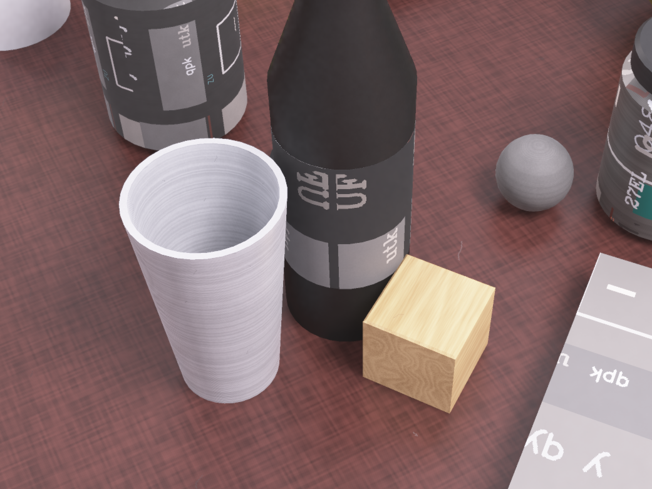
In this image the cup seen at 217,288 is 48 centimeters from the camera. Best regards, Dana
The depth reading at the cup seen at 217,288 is 48 centimeters.
